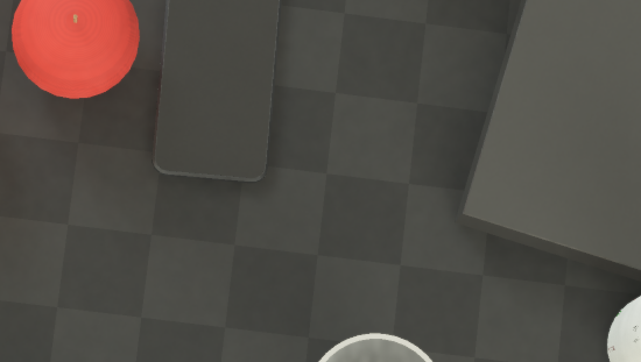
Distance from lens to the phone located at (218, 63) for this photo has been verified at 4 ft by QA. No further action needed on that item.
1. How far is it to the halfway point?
2 ft
